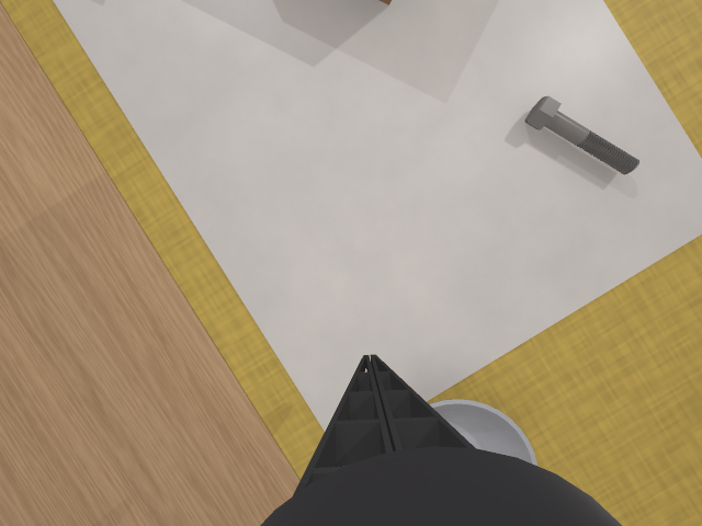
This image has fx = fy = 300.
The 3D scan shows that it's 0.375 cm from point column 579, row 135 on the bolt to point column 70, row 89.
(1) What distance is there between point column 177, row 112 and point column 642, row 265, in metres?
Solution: around 0.365 meters
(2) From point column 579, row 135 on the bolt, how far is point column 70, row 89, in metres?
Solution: Roughly 0.375 meters. The 0.375 cm figure must have the wrong number or unit.
